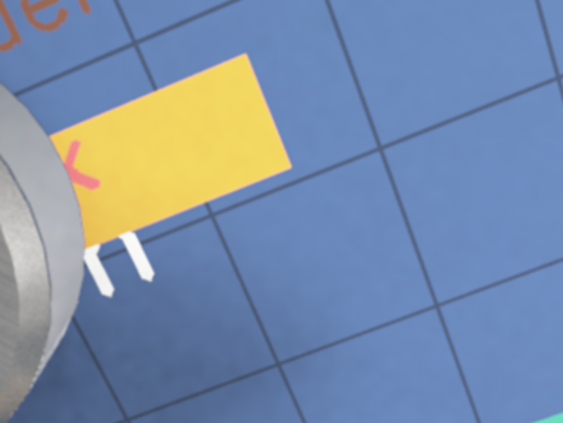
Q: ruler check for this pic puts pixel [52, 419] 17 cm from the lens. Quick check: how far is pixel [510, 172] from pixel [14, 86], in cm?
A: 10.4 centimeters
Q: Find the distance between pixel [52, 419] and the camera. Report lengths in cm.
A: 17 centimeters
